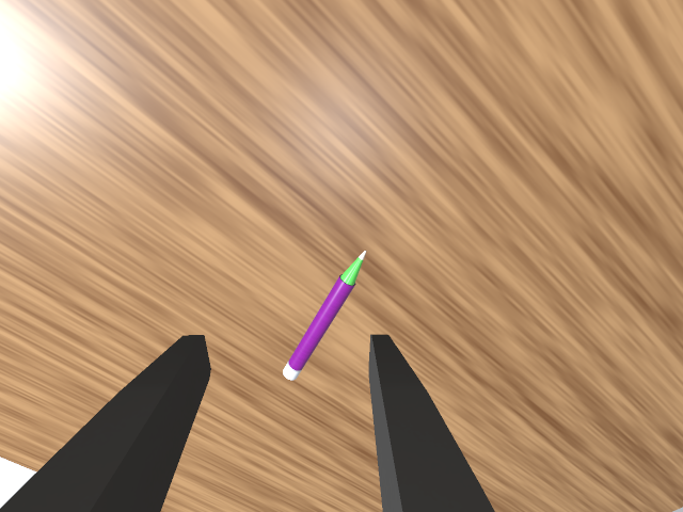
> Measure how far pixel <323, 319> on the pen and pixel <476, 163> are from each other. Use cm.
approximately 11 centimetres
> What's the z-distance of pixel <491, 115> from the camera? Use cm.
approximately 15 centimetres
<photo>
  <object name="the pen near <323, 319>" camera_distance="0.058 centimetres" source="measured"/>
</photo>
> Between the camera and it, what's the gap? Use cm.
I think there's been a mix-up: it looks like 18 centimetres, not 0.058 centimetres.
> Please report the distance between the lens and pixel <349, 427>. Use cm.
approximately 23 centimetres
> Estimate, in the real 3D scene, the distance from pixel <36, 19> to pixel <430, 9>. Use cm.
approximately 15 centimetres
